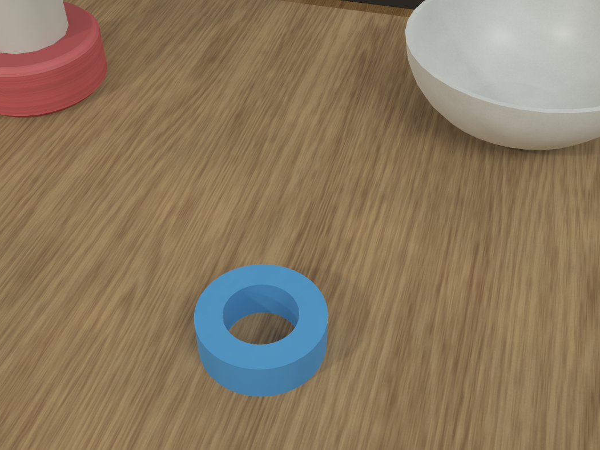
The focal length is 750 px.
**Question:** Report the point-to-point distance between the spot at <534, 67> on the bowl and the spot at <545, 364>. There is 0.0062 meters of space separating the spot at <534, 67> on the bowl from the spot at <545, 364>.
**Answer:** 0.0062 meters can't be right. It looks like about 0.22 meters.

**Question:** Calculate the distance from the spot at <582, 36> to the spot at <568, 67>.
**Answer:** 0.02 meters

